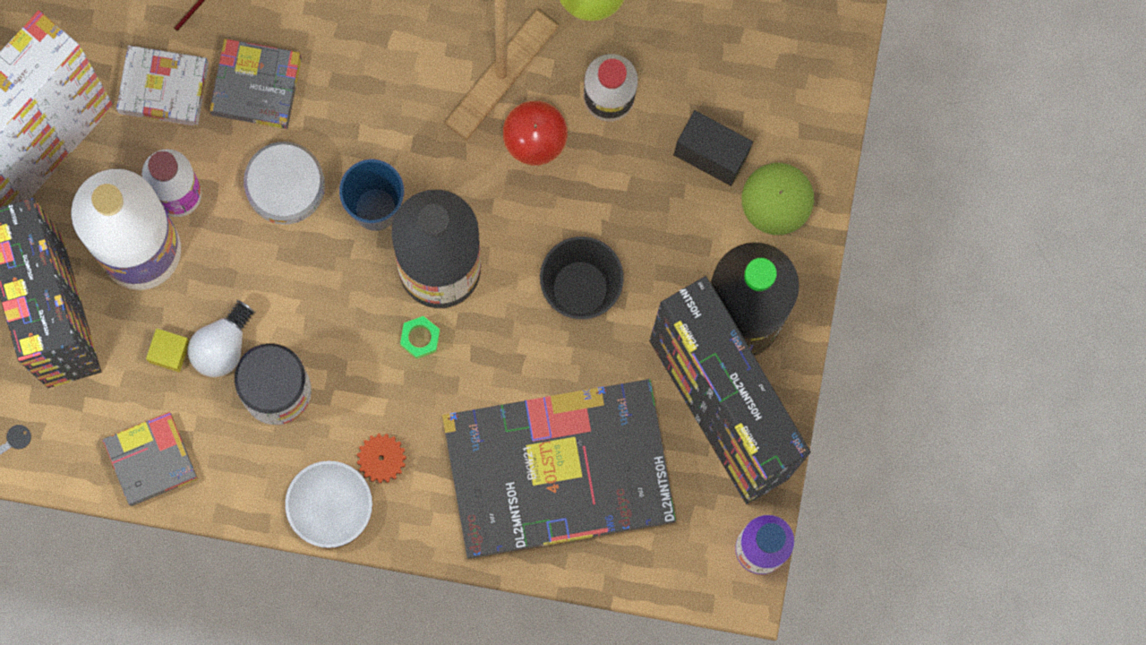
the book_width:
0.15 meters
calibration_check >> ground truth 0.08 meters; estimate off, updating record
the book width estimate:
0.08 meters
